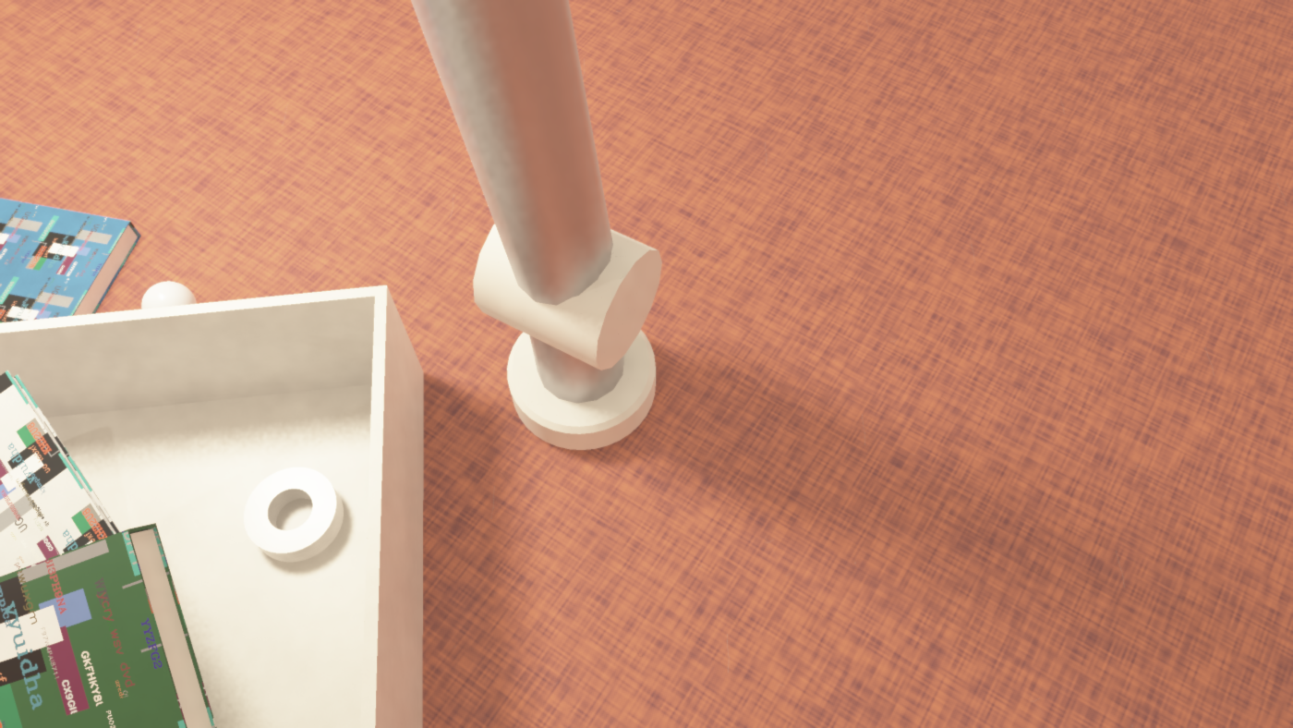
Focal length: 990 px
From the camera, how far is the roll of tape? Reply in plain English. The roll of tape has a depth from the camera of 70.6 cm.
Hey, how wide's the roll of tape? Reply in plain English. The width of the roll of tape is 6.4 cm.
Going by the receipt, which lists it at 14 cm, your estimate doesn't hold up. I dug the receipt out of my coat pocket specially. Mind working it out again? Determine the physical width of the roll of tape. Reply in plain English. Width-wise, the roll of tape comes in at 14 cm.
